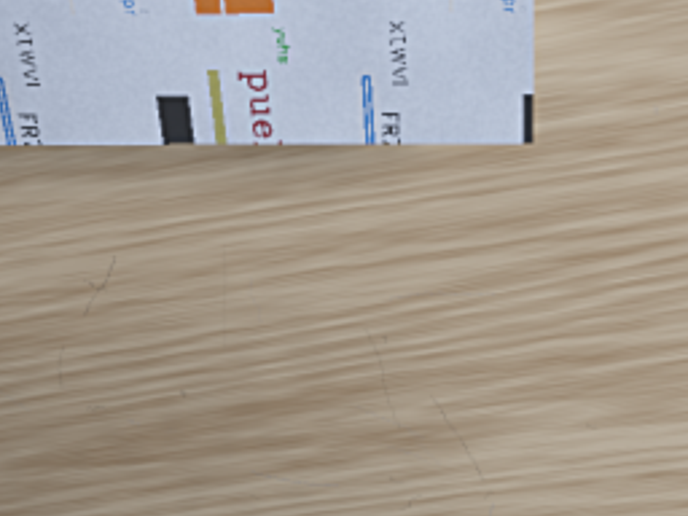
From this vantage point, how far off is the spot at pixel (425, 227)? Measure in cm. Roughly 23.9 cm from the viewpoint.
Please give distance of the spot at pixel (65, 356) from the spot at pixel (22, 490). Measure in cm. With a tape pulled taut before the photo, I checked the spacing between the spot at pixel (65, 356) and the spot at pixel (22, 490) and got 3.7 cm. Based on your figure, 3.7 cm.
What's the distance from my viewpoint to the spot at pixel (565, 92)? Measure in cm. That's 22.6 cm.
